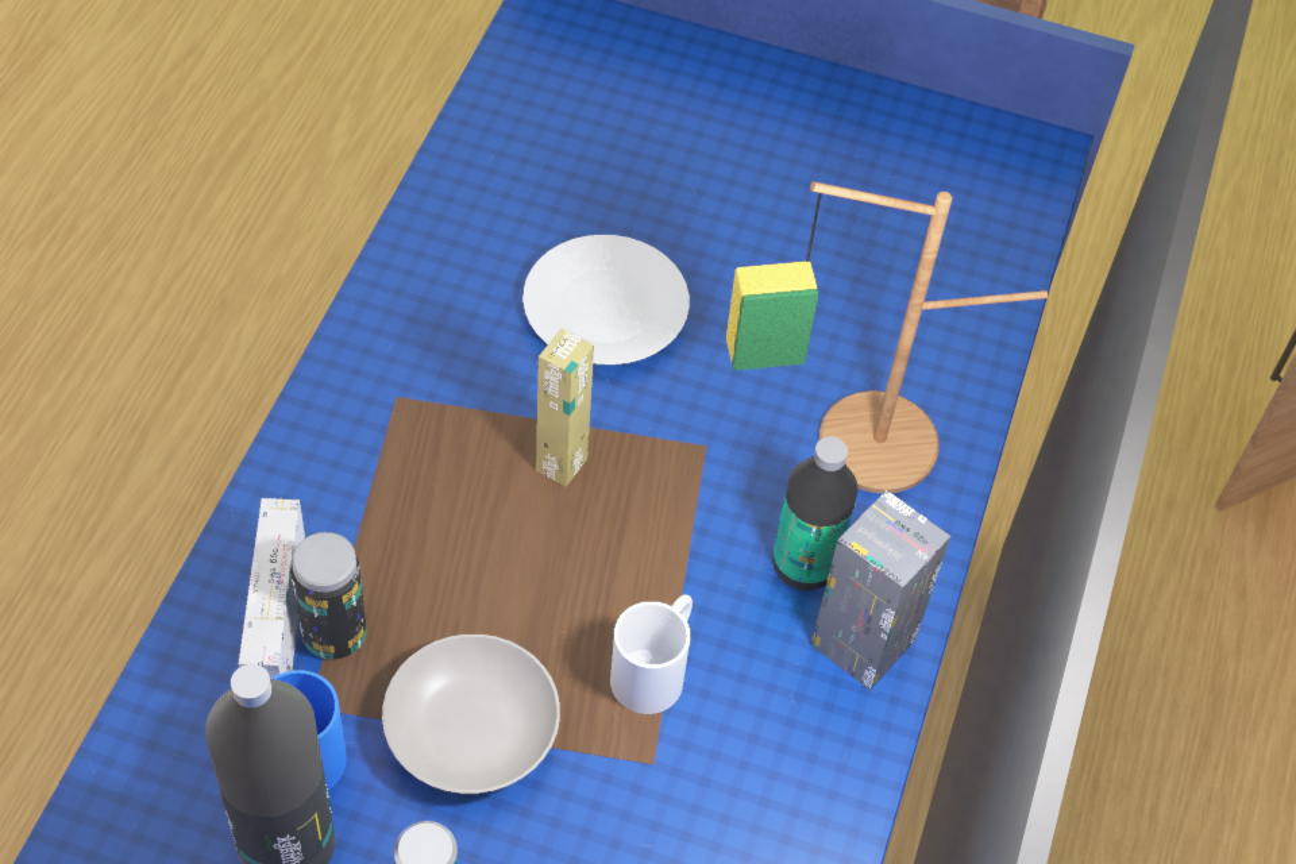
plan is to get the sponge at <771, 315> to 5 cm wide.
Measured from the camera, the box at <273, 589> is 185 cm away.
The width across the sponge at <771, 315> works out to 8 cm.
